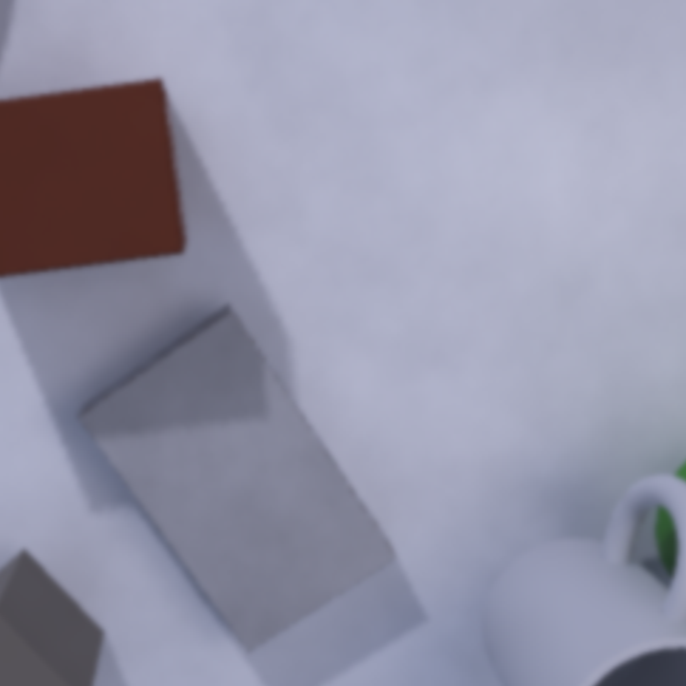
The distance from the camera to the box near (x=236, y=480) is 402 mm.
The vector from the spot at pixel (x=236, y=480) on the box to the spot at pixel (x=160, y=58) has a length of 142 mm.
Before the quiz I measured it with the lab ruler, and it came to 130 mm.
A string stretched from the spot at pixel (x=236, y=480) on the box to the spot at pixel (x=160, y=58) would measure 130 mm.
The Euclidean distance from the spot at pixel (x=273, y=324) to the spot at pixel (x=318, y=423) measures 36 mm.
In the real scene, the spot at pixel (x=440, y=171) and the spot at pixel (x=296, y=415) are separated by 88 mm, point to point.
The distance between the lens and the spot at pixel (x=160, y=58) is 373 mm.
